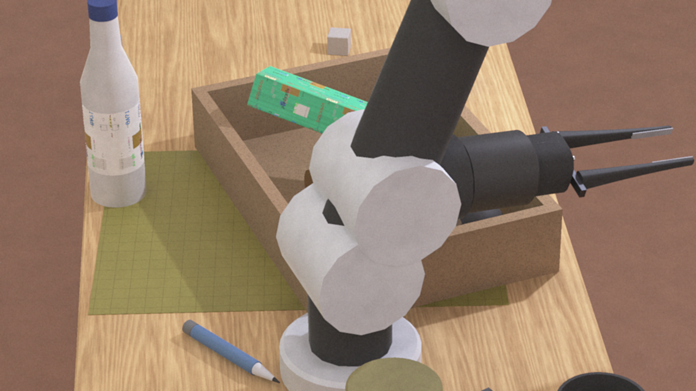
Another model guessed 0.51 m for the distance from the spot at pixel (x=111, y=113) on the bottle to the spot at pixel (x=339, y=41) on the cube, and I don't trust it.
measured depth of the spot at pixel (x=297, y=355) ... 1.82 m
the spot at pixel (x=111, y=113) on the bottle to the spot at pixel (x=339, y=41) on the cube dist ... 0.42 m
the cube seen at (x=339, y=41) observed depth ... 2.38 m
